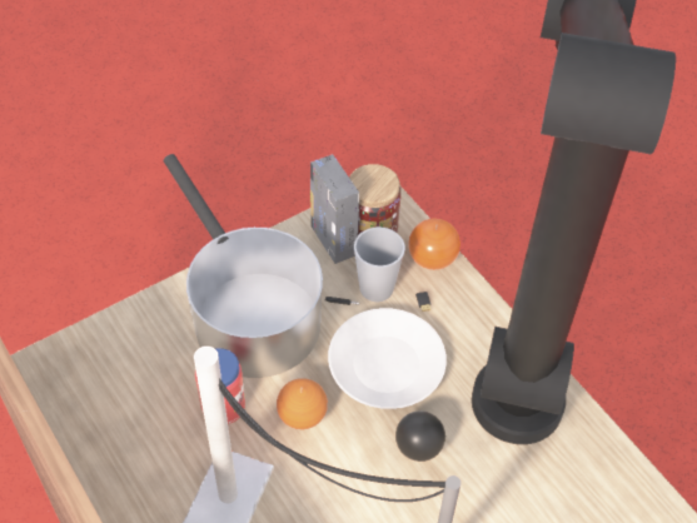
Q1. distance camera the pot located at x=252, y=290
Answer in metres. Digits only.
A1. 1.71

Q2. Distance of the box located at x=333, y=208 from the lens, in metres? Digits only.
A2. 1.65

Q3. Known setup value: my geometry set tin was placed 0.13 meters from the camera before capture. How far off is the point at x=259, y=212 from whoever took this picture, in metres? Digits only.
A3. 2.97

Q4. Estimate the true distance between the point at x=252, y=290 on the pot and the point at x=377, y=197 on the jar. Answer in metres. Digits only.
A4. 0.25

